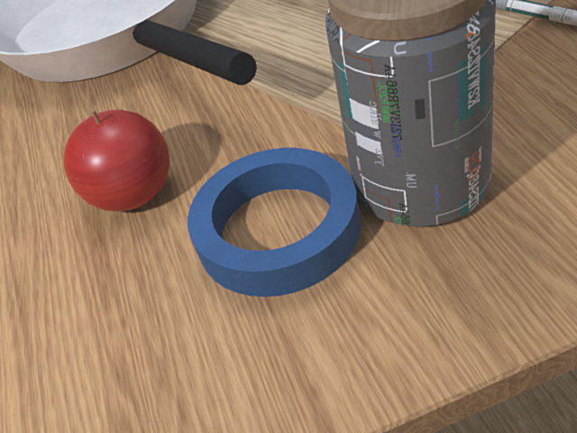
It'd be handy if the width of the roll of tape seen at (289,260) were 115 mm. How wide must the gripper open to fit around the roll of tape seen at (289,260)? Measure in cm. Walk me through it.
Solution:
Distance: about 40.6 cm
Endpoints: (193, 243), (357, 201)
Size in pixels = sqrt((357 - 193)^2 + (243 - 201)^2) = 169 px
Focal length: about 670 px
Actual size = distance * size in pixels / focal length = 40.6 * 169 / 670 = 10.2 cm
